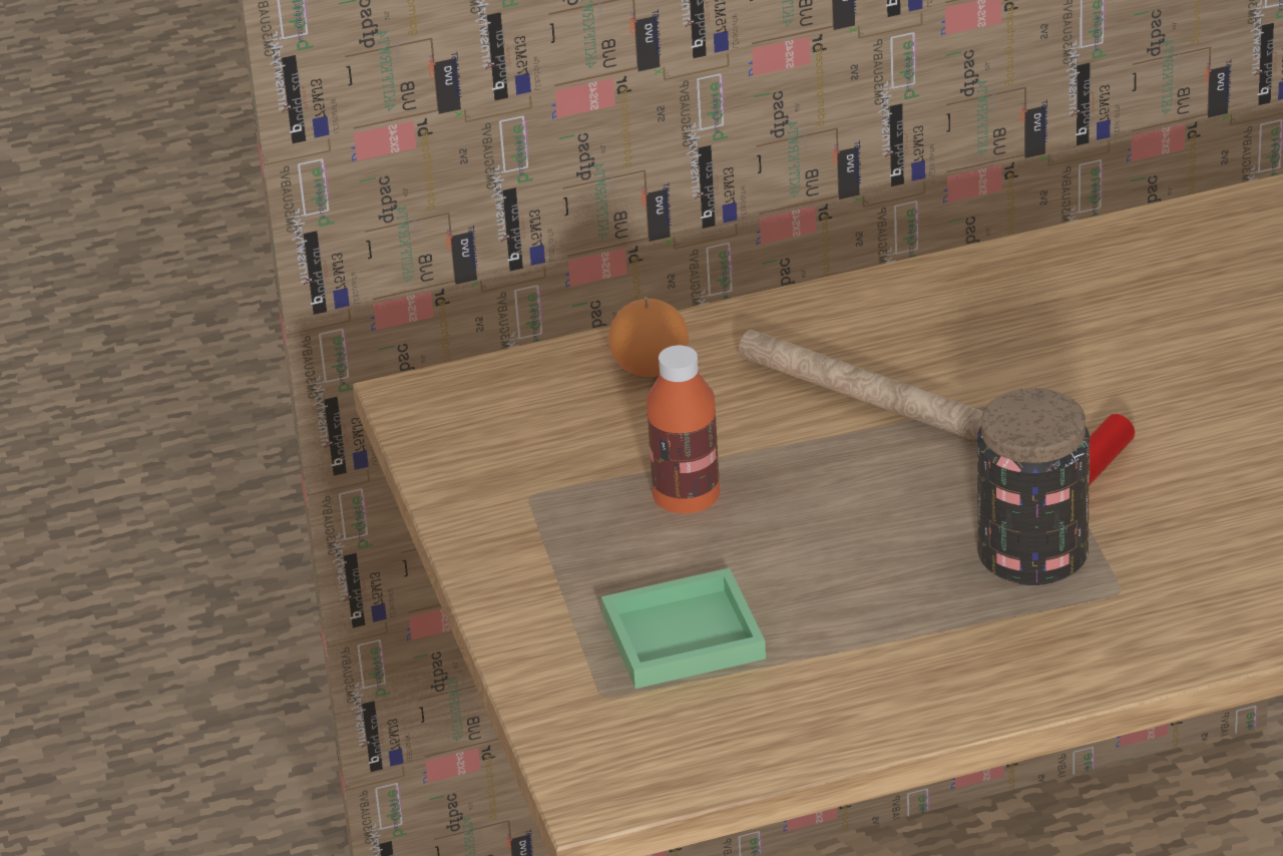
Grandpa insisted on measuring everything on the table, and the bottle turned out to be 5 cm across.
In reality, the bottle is 5 cm wide.
